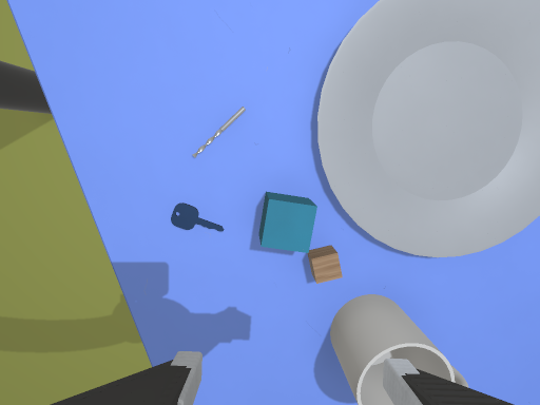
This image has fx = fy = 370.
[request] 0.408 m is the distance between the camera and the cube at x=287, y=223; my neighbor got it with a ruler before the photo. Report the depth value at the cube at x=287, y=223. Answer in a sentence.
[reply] In camera coordinates, the cube at x=287, y=223 has a depth of 0.408 m.
